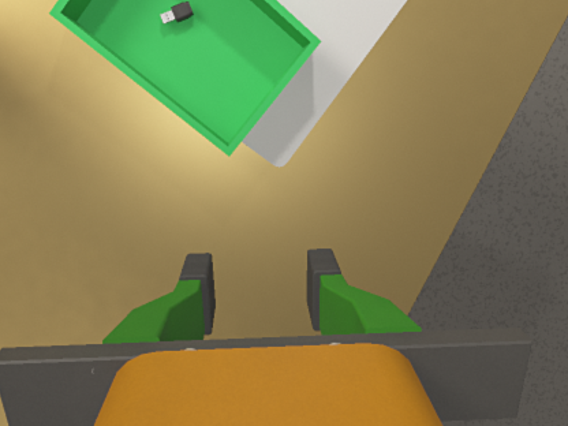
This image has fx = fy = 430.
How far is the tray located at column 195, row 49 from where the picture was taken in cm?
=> 41.6
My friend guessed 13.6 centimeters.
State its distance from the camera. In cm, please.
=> 41.6
